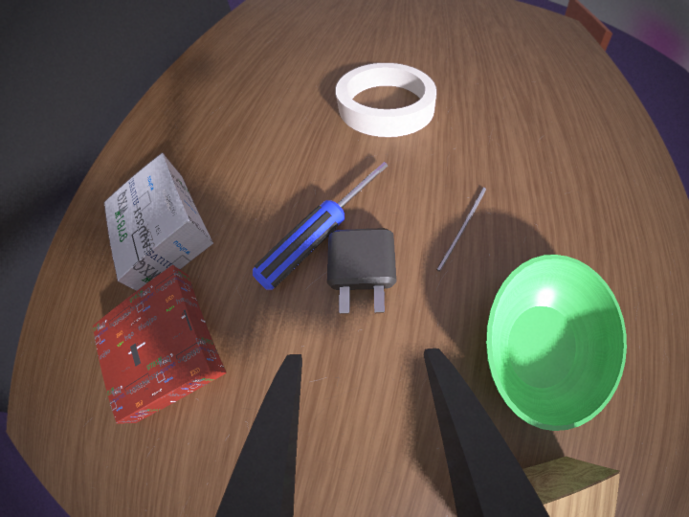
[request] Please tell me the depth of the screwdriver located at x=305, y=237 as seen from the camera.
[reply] roughly 20 cm
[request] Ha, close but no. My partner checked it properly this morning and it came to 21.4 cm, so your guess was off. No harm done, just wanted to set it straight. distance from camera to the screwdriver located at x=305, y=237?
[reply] 21.4 cm
